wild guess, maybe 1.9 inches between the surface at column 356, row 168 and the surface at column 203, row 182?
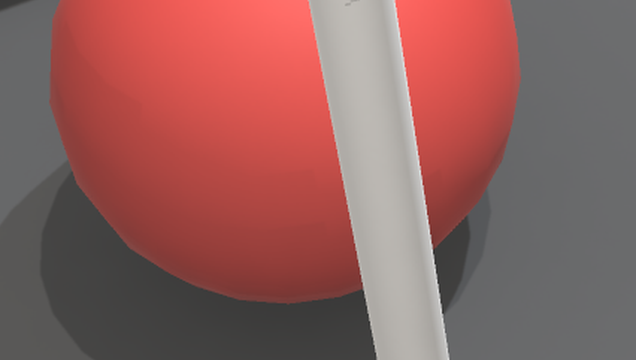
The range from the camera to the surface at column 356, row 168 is 6.7 inches.
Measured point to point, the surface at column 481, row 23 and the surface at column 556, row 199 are 1.8 inches apart.
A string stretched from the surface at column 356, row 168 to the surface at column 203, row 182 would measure 4.3 inches.
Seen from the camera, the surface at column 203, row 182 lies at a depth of 10.9 inches.
